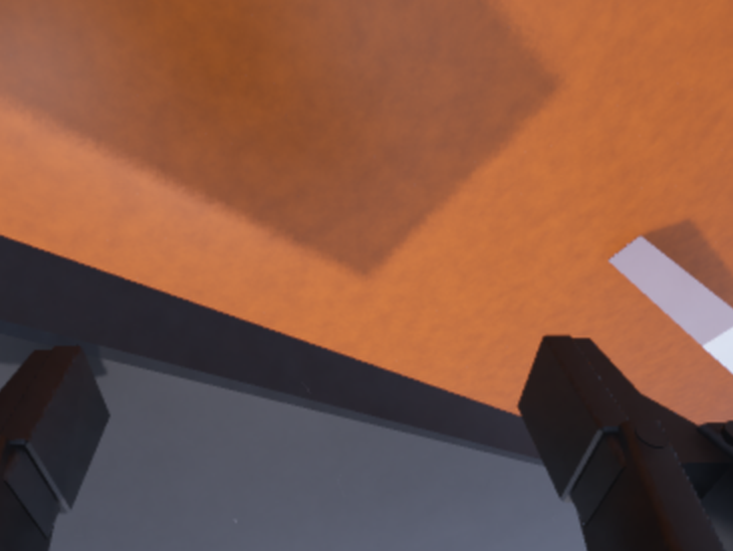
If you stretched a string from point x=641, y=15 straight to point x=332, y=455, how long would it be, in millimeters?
about 1248 mm
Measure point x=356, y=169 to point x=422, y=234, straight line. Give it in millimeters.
about 316 mm
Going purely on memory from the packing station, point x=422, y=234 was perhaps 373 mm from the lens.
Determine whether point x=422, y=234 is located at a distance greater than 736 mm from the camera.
yes
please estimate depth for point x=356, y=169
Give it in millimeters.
about 1079 mm
